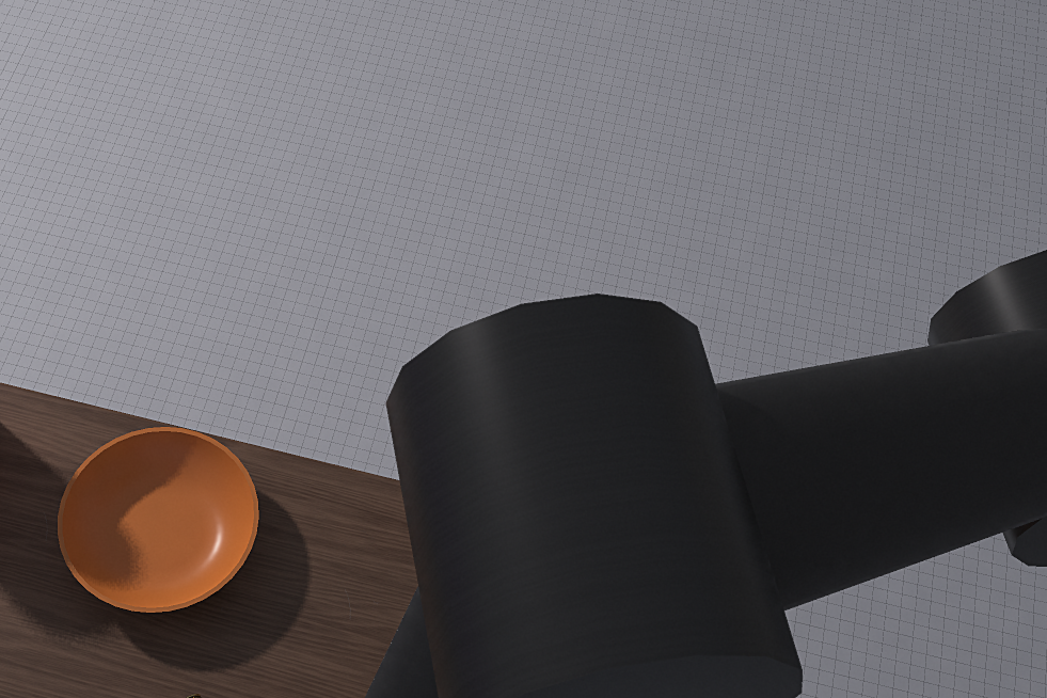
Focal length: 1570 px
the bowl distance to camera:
99.9 centimetres
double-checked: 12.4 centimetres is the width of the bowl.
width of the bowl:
12.4 centimetres
